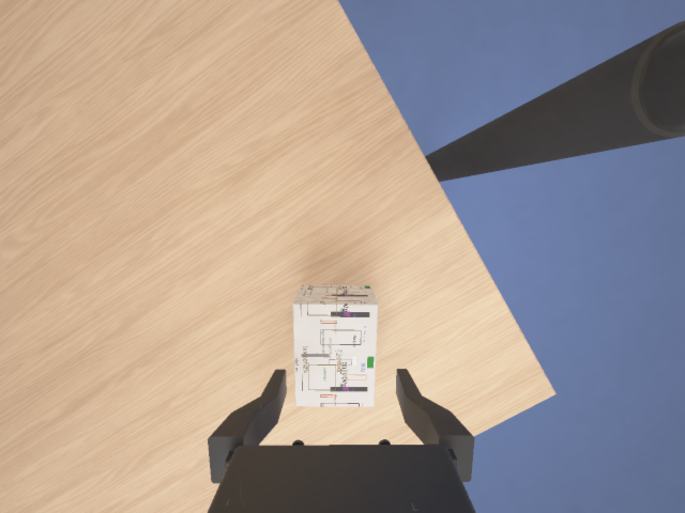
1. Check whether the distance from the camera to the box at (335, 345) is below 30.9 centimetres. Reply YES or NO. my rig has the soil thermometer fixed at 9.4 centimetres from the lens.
YES
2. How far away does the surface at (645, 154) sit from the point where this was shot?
114 centimetres
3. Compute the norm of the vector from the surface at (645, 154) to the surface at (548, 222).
45.3 centimetres
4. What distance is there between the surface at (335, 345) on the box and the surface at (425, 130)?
110.7 centimetres
